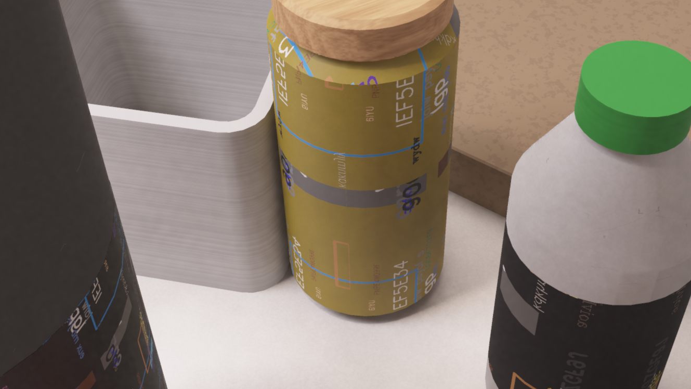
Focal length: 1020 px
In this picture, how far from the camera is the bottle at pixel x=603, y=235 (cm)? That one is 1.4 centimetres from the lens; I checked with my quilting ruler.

1.4 centimetres can't be right. It looks like about 26.9 centimetres.

